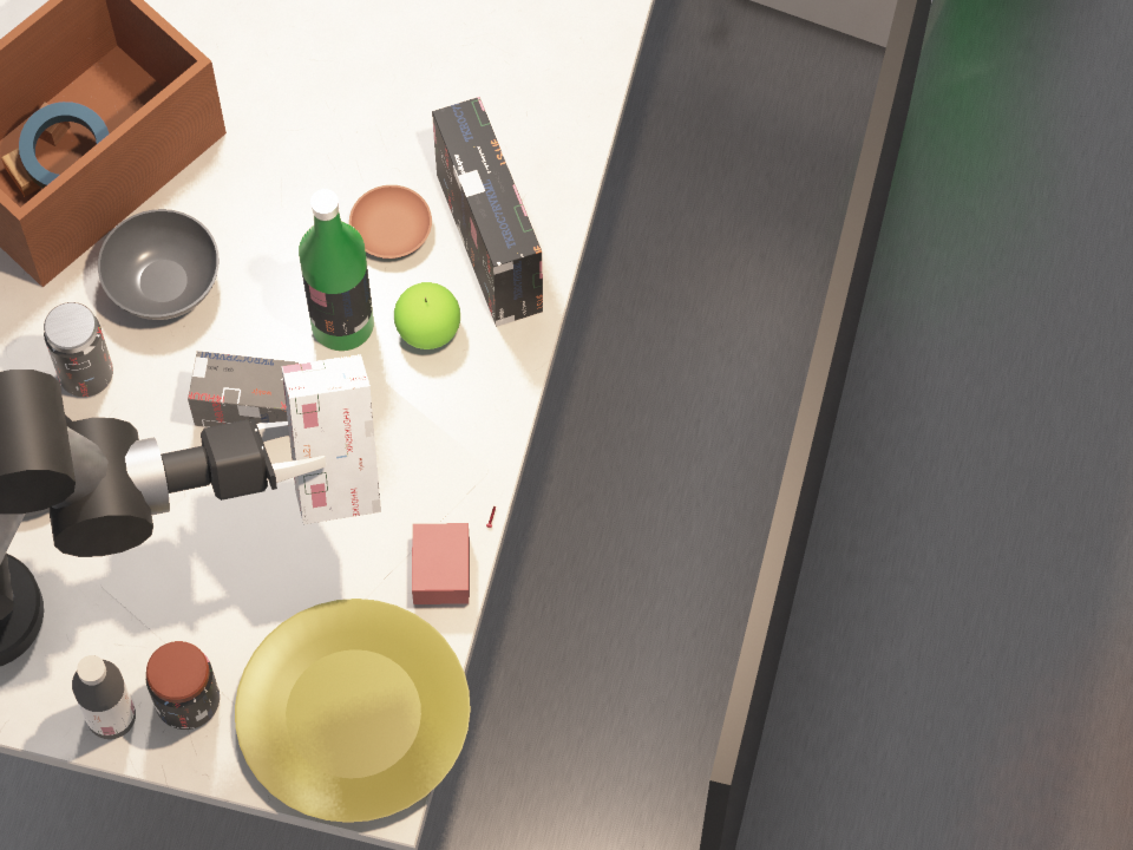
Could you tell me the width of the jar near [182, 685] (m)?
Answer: Approx. 0.07 m.
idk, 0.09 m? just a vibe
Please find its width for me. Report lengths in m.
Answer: Approx. 0.07 m.
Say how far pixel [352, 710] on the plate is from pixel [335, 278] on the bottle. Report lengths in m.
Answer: Approx. 0.49 m.
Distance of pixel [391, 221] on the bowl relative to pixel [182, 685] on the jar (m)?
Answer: Approx. 0.67 m.
